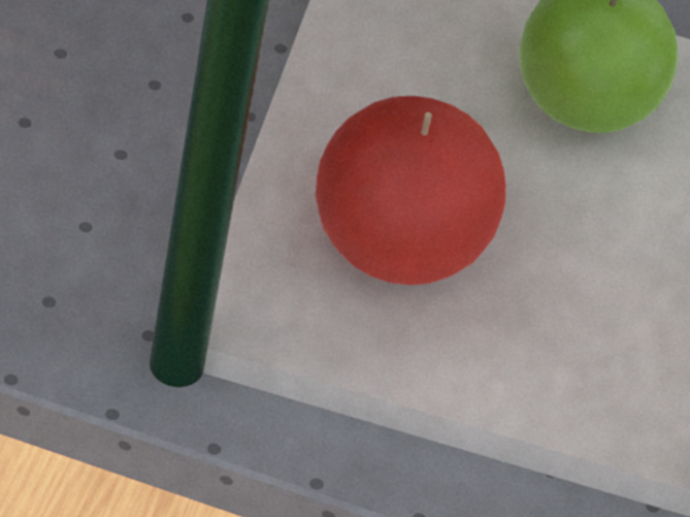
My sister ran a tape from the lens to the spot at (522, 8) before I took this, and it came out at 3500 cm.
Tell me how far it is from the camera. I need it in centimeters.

About 154 cm, going by the photo. Is 3500 cm a typo?

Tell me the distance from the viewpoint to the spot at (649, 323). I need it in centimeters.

I'd say 144 cm.

